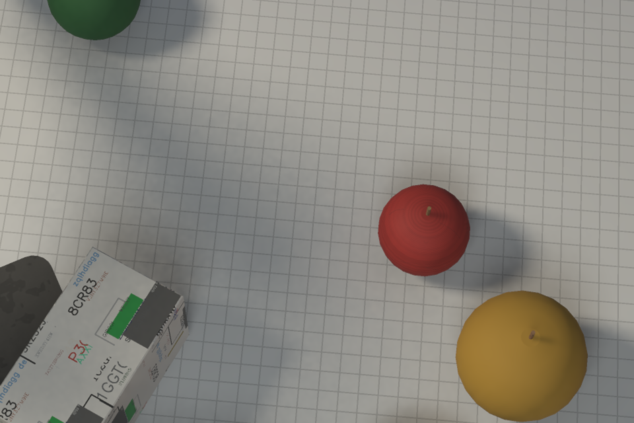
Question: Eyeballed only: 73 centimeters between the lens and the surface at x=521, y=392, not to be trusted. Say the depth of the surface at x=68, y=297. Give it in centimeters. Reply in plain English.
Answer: 96.7 centimeters, roughly.

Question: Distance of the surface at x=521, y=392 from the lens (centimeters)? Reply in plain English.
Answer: The depth is 96.7 centimeters.

